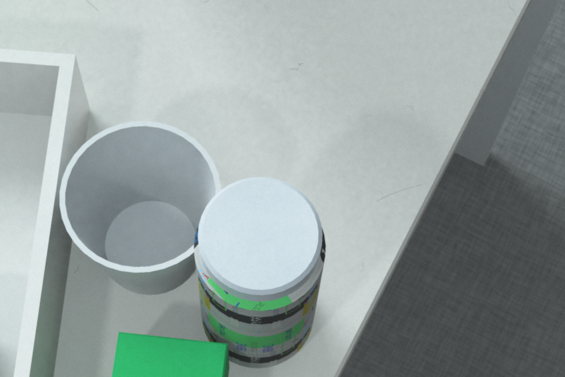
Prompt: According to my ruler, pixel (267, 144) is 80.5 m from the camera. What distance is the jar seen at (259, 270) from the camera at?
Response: 62.2 centimetres

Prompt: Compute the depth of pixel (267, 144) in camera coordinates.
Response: I think there's been a mix-up: it looks like 80.5 centimetres, not 80.5 m.

